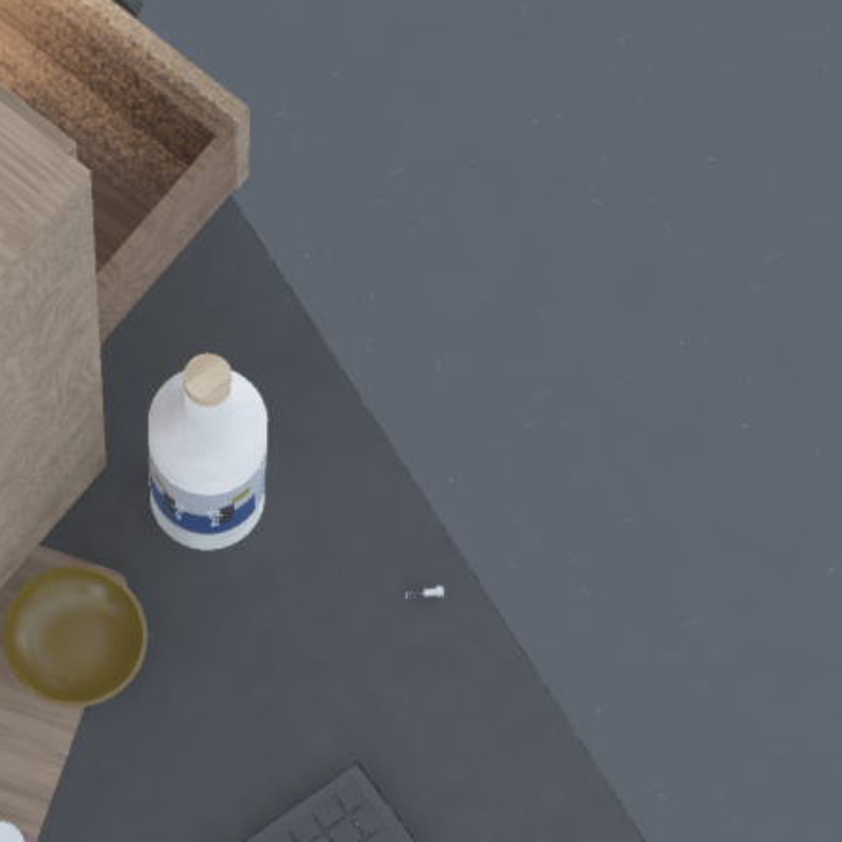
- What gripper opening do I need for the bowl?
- 9 cm
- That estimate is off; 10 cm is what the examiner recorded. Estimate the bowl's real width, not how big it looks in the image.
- 10 cm
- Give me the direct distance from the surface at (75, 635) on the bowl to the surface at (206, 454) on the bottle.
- 25 cm
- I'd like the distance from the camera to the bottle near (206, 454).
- 457 cm
